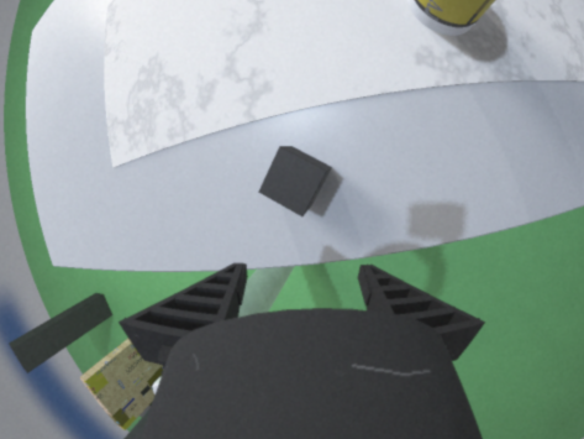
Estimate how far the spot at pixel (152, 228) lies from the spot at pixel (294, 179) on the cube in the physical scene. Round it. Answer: ~17 cm
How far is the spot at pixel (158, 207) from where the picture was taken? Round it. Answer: ~23 cm
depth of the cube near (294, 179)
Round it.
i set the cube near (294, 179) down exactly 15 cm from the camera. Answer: 15 cm
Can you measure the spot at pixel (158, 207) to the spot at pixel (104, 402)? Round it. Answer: ~102 cm
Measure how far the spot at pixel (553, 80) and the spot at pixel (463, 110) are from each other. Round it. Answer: ~10 cm
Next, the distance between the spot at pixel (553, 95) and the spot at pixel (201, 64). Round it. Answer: ~29 cm
